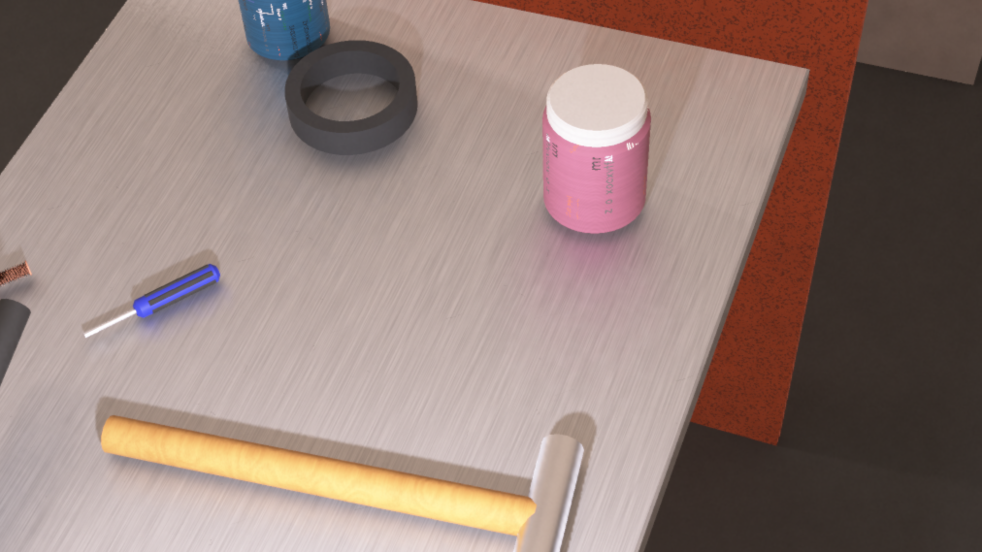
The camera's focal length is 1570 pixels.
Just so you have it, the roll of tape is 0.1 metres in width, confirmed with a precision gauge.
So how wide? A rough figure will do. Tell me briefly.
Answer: Width-wise, the roll of tape comes in at 0.1 metres.
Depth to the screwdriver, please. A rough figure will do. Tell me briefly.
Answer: Relative to the camera, the screwdriver sits at a depth of 1.12 metres.
